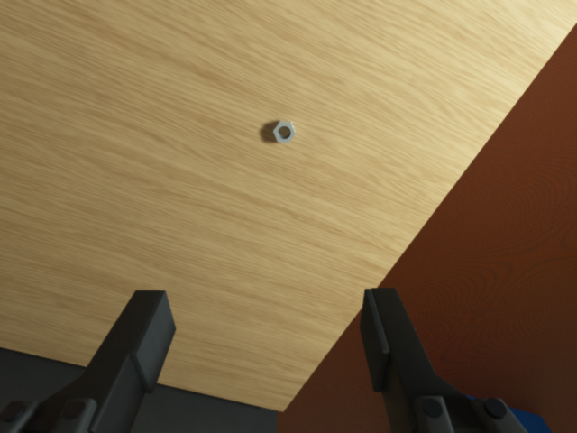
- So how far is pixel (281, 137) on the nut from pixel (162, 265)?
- ~0.222 meters
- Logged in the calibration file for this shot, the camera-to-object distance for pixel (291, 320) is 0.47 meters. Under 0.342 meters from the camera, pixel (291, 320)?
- No.
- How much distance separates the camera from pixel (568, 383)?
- It's 1.761 meters away.
